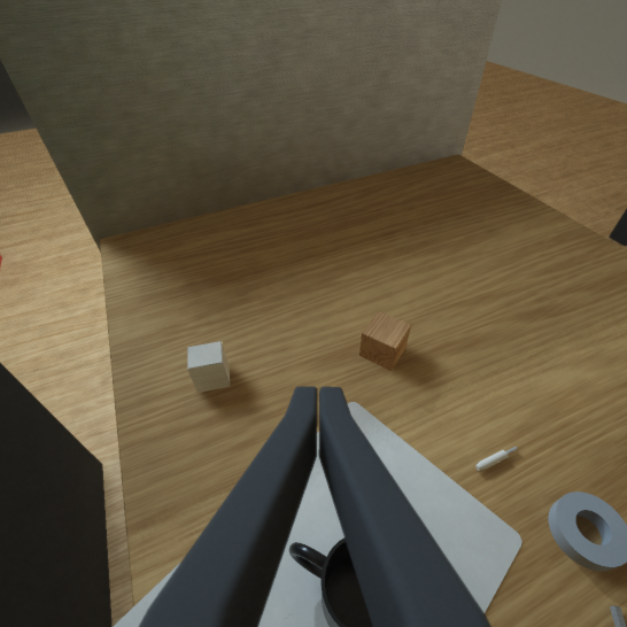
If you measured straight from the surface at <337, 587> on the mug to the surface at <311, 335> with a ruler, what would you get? about 32.3 cm
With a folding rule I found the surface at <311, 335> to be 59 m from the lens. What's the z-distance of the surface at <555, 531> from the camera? about 39 cm
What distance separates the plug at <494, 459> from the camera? about 44.1 cm
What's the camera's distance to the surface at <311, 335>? It looks closer to 59.3 cm, so I'd double-check that 59 m.
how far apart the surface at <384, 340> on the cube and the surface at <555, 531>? about 27.2 cm
